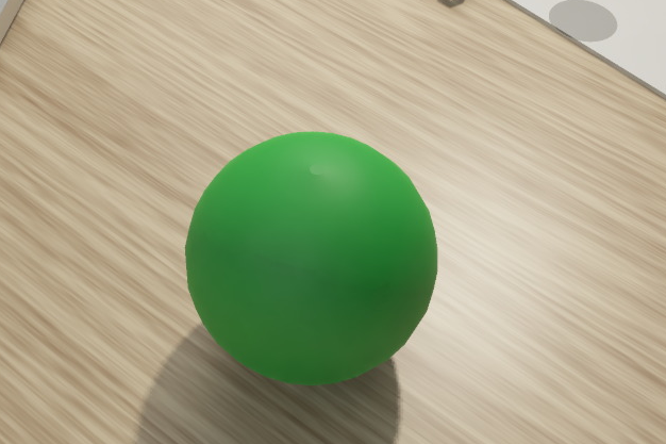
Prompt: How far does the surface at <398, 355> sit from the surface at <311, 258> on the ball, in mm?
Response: 57 mm

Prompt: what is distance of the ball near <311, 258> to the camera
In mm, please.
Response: 208 mm

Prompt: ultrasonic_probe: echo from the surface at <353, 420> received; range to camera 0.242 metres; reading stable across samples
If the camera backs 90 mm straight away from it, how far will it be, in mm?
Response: 332 mm

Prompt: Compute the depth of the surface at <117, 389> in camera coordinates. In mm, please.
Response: 244 mm

